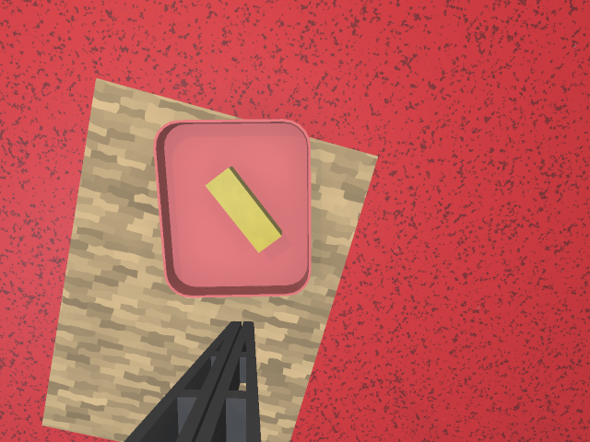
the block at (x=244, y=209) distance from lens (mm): 359
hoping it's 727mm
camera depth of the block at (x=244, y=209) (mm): 359
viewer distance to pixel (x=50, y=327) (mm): 410
